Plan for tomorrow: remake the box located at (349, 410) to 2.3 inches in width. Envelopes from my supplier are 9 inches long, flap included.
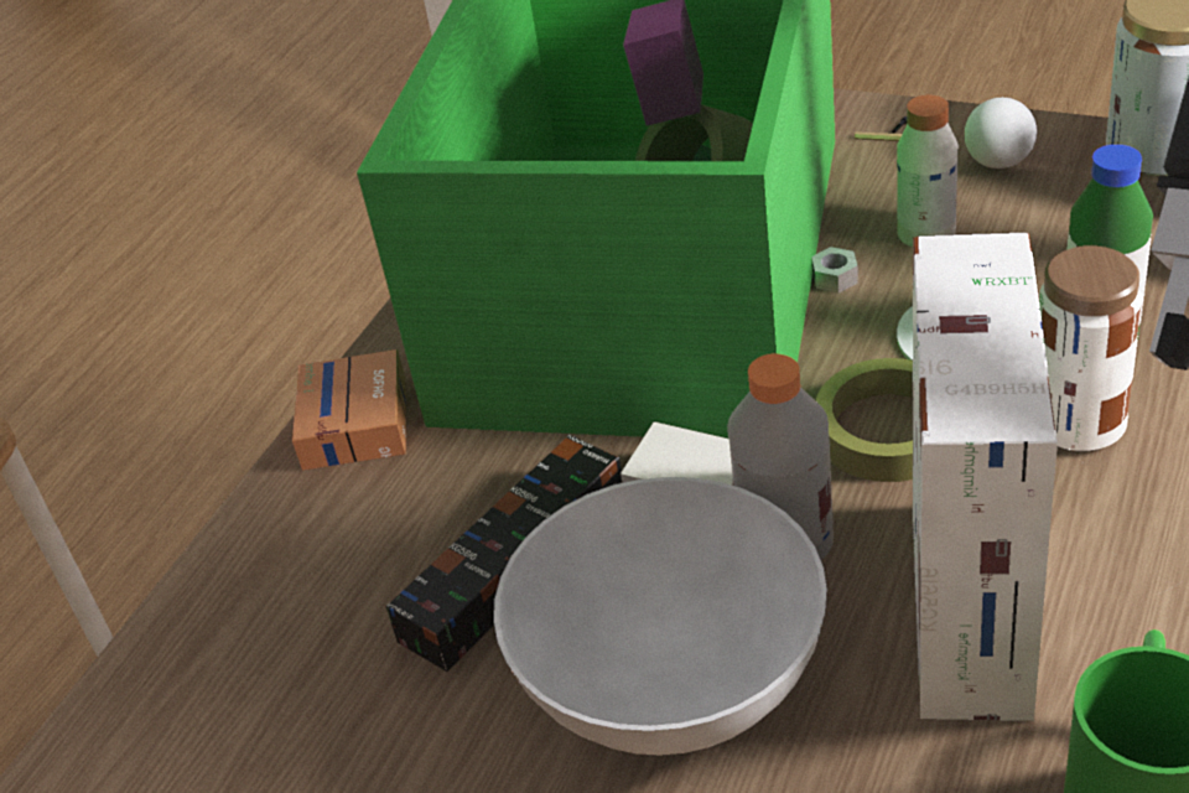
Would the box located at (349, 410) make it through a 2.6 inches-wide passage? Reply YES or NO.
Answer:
NO.
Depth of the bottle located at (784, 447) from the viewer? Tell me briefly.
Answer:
The distance between the lens and the bottle located at (784, 447) is 36.6 inches.
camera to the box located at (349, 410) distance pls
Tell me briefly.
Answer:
The z-distance from the camera to the box located at (349, 410) is 44.2 inches.
